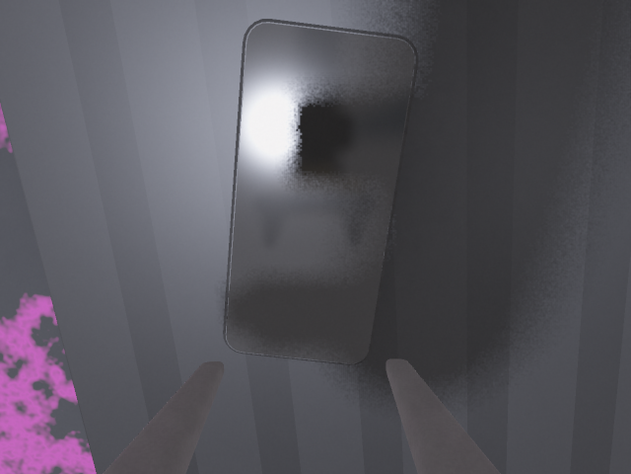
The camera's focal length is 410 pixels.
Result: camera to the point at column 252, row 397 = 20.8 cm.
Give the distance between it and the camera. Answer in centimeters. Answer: 20.8 cm.
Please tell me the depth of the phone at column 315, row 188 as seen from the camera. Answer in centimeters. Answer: About 17.4 cm.
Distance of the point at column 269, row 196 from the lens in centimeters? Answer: About 17.5 cm.
